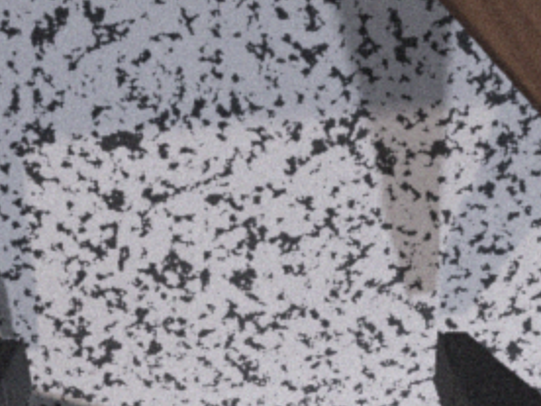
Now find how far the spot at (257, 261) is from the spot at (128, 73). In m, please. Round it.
0.05 metres
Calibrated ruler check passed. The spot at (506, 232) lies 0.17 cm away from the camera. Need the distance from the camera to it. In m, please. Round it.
I think there's been a mix-up: it looks like 0.17 metres, not 0.17 cm.
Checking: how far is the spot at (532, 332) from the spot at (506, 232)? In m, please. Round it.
0.03 metres
